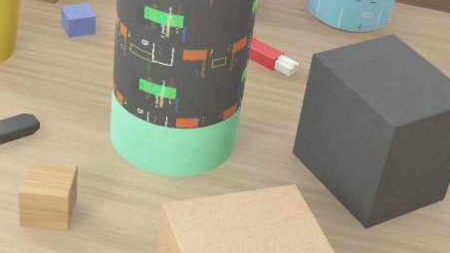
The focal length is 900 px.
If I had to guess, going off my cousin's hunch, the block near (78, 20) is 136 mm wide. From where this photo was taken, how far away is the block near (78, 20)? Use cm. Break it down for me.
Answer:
Physical size ≈ 2.8 cm
Edge pixels: (61, 22), (94, 18)
Size in the image = √((94 - 61)² + (22 - 18)²) = 33 px
Depth = focal length × physical size / size in the image = 900 × 2.8 / 33 = 76.4 cm
